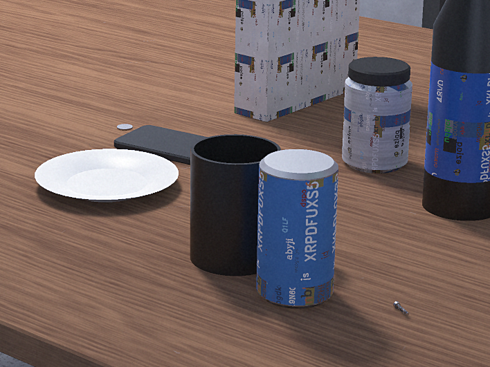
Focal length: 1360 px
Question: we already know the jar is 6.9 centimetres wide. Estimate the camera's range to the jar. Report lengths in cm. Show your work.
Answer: Real size = 6.9 cm (as stated)
Opposite edges: (344, 113), (410, 116)
Size in the image = sqrt((410 - 344)^2 + (116 - 113)^2) = 66 px
Distance = focal length * real size / size in the image = 1360 * 6.9 / 66 = 142.2 cm
